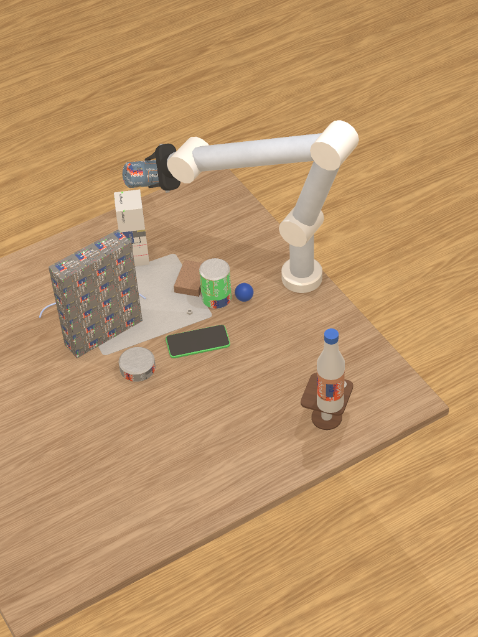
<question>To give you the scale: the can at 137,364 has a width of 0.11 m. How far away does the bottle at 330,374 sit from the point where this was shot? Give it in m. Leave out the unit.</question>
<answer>3.71</answer>
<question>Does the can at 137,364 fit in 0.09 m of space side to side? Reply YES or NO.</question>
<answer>NO</answer>
